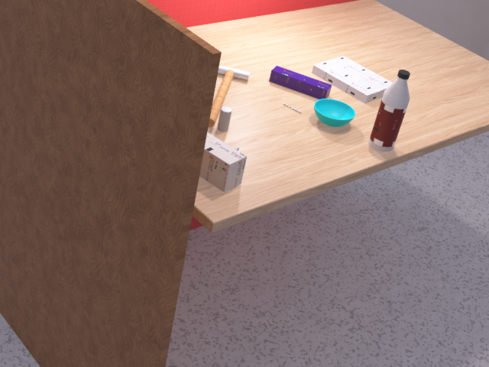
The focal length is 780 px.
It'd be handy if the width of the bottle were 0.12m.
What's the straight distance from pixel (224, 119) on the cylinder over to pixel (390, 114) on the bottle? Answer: Looks like 0.43m.
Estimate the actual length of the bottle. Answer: 0.23m.
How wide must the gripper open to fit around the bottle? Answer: About 0.07m across.
